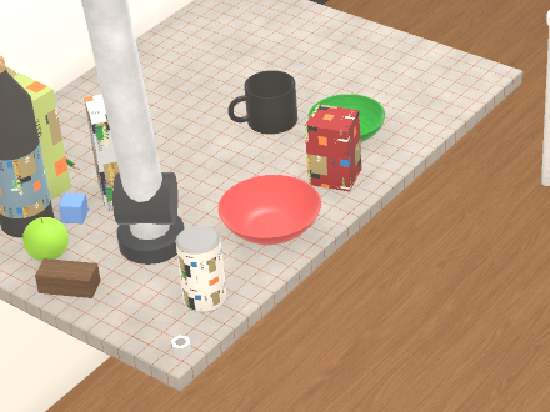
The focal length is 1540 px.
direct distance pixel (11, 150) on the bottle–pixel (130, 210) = 0.21 metres
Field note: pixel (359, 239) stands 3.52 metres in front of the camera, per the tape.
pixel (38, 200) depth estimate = 2.47 metres
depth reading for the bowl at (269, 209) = 2.51 metres
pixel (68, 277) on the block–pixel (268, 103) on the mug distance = 0.51 metres
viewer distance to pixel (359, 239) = 3.52 metres
